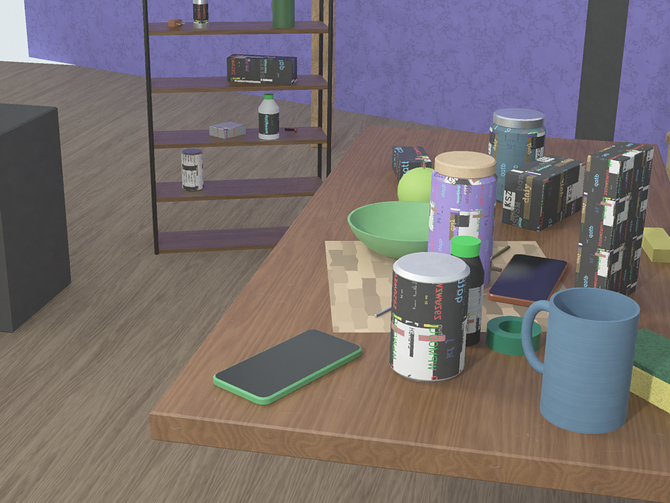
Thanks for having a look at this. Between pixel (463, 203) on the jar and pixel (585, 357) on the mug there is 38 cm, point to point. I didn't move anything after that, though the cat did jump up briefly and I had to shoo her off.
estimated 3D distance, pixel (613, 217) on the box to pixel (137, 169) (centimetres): 377
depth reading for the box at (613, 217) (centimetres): 135
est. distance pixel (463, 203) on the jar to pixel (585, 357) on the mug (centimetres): 38
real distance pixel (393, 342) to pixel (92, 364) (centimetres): 197
